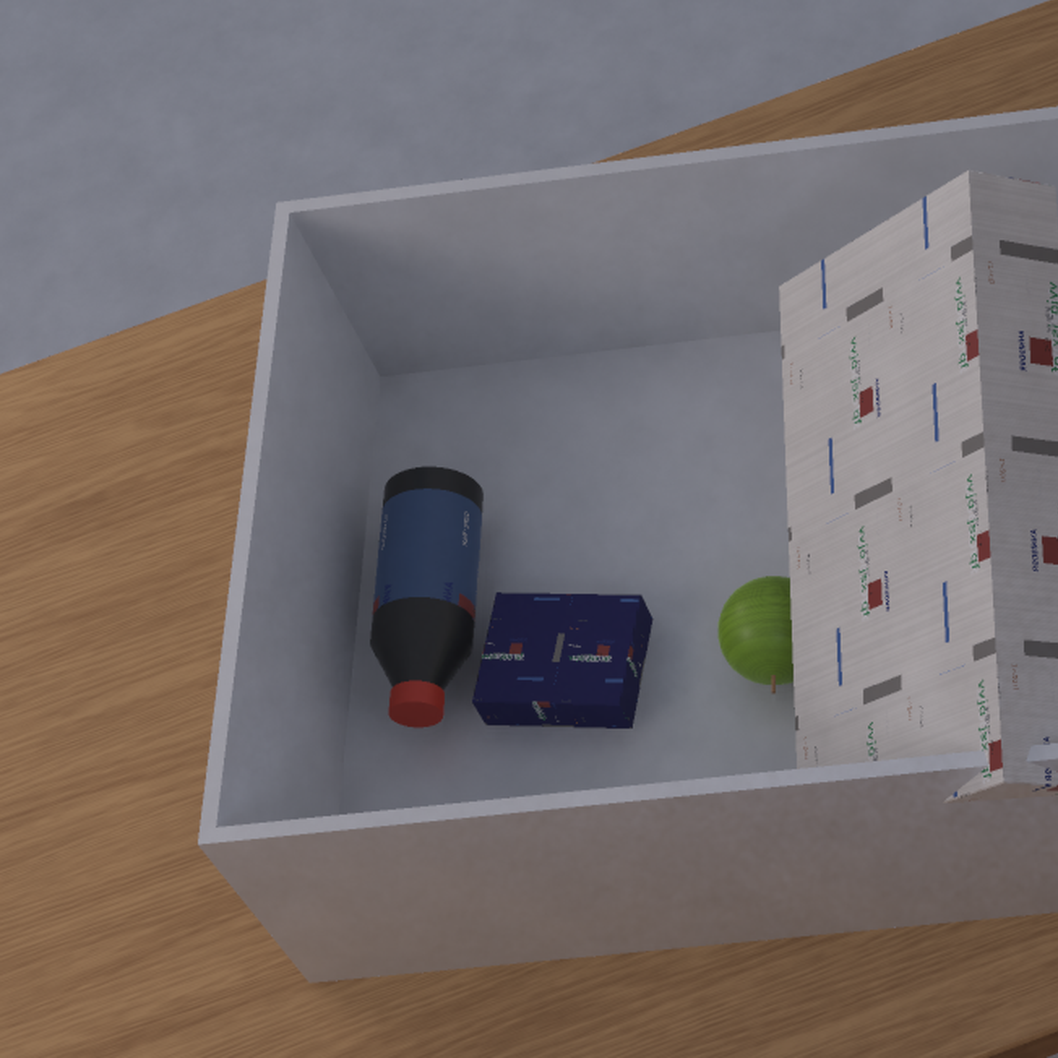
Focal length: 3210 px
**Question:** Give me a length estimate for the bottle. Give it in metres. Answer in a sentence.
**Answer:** I'd put the bottle at 0.15 m.

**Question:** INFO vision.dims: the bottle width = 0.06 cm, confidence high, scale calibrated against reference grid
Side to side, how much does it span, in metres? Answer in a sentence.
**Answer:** I think there's been a mix-up: it looks like 0.06 m, not 0.06 cm.

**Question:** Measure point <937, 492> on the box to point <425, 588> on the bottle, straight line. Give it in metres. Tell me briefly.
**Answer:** Around 0.34 m, point to point.

